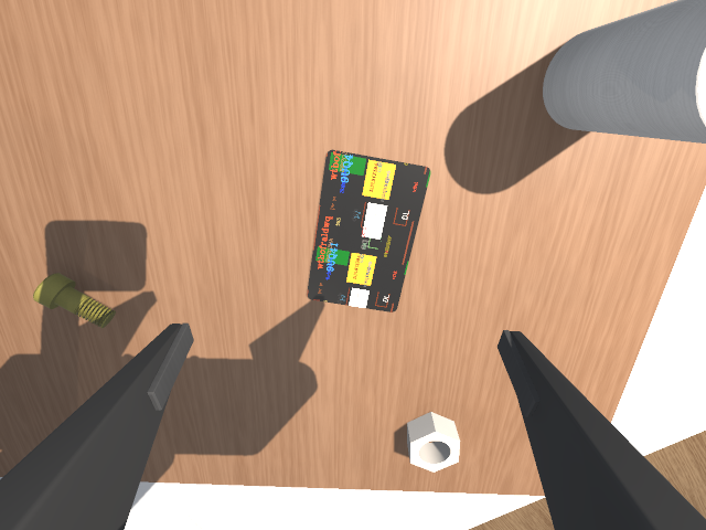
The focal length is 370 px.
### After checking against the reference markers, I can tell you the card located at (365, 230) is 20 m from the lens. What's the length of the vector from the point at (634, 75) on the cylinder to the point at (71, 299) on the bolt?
27.3 cm

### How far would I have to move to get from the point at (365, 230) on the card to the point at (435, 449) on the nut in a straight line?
16.4 cm

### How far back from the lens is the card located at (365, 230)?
That 20 m doesn't fit this picture. I'd estimate 20.3 cm.

